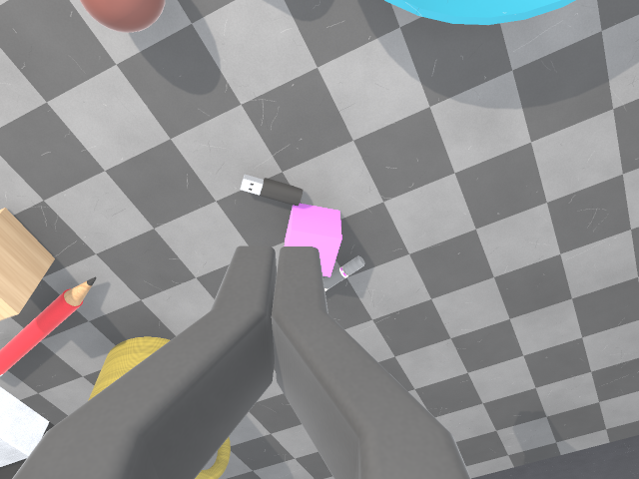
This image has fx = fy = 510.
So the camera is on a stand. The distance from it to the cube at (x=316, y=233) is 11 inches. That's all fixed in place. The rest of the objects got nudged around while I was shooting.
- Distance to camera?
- 11 inches
